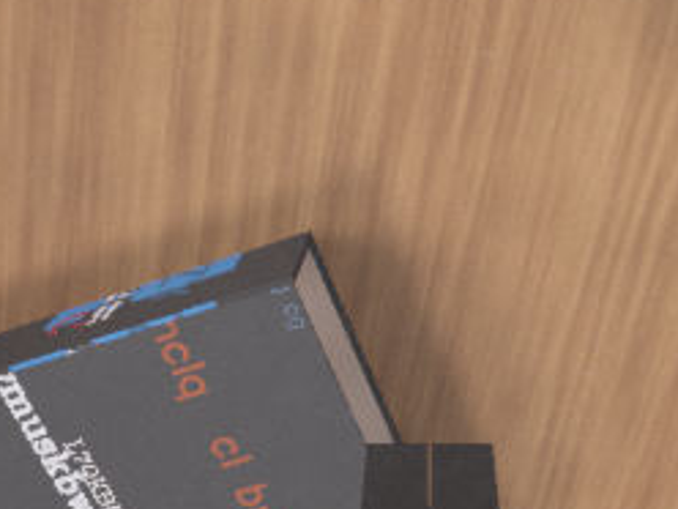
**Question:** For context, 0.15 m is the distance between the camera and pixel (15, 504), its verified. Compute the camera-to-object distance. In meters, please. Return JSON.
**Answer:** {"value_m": 0.15}

